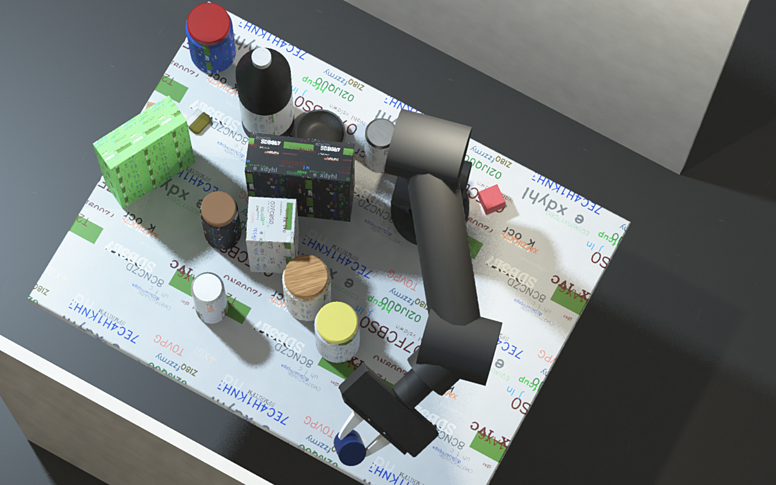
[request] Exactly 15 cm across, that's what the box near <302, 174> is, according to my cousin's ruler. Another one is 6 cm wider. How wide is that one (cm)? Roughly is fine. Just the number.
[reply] 21
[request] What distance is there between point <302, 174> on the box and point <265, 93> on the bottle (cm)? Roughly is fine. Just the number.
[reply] 12
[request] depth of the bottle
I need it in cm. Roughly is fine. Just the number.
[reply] 353
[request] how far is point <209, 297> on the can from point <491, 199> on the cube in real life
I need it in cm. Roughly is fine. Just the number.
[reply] 44
